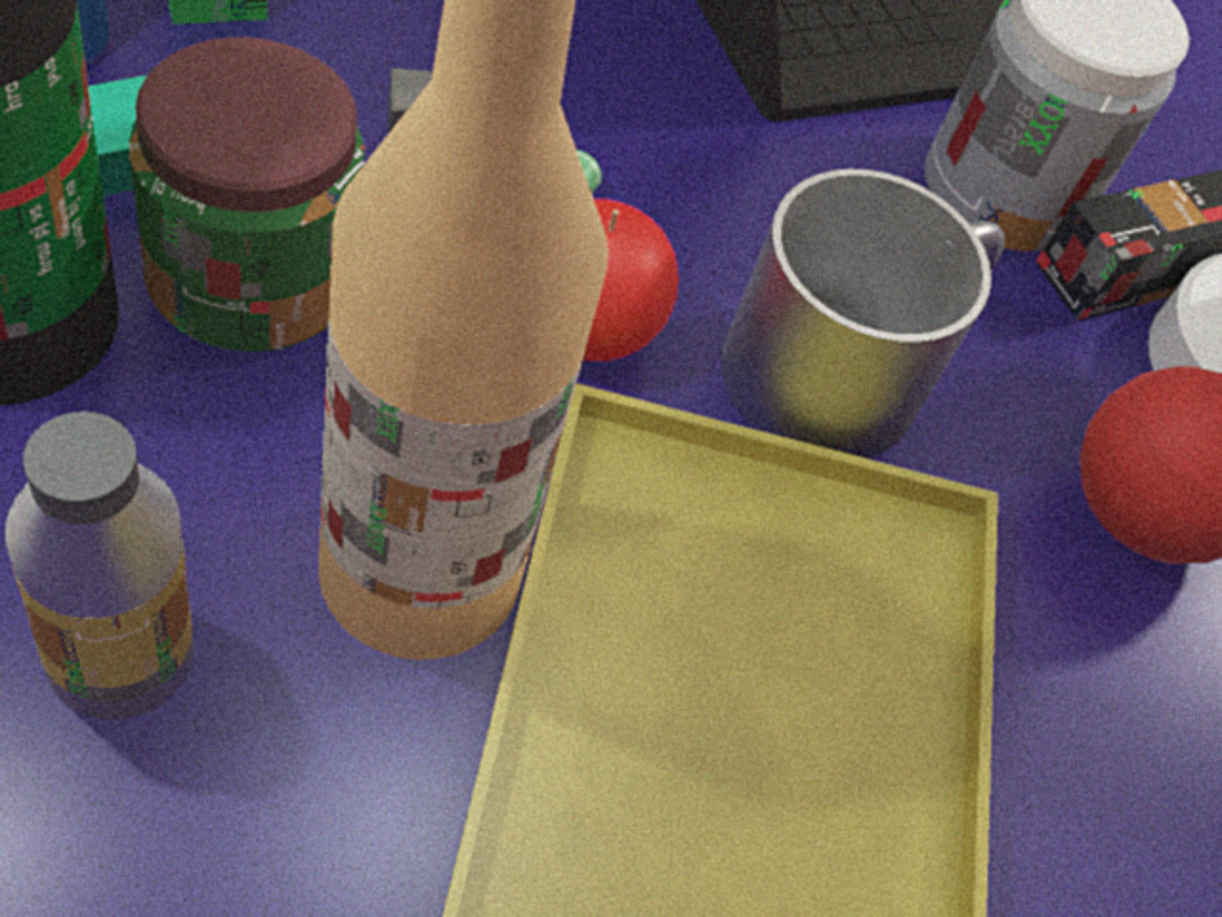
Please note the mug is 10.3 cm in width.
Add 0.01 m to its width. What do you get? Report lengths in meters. 0.113 m
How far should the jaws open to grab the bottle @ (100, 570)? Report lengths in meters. About 0.059 m
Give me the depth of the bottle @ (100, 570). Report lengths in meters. About 0.514 m
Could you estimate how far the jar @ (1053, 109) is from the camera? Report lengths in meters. About 0.768 m
